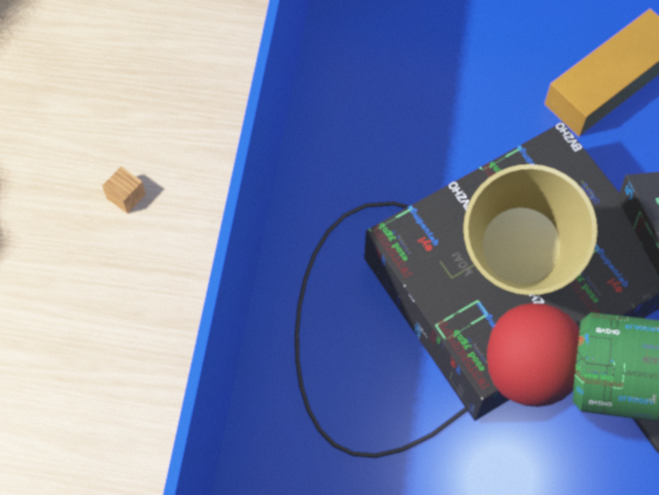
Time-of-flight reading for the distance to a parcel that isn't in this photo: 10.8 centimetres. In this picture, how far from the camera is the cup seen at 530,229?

~90.3 centimetres

